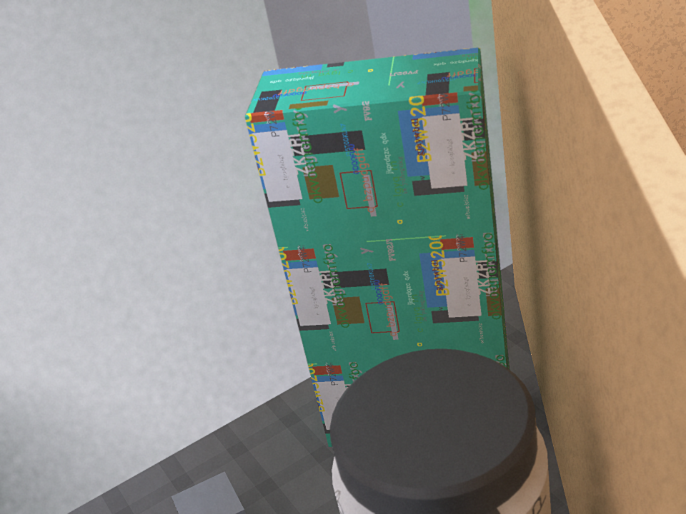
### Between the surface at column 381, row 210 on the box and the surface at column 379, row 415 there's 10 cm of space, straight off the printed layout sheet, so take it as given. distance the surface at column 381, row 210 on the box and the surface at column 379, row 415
Using the given value, 10 cm.

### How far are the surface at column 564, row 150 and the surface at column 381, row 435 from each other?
9 cm

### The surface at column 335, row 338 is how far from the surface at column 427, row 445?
Straight line: 13 cm.

